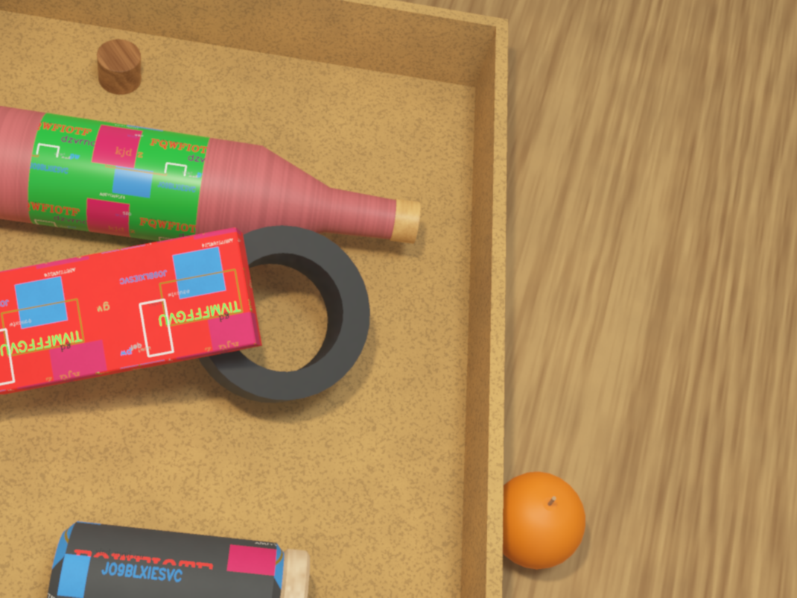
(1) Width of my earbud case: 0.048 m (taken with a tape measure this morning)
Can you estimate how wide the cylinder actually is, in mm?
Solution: approx. 31 millimeters
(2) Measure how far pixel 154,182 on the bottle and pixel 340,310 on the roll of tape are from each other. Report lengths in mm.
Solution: approx. 149 millimeters
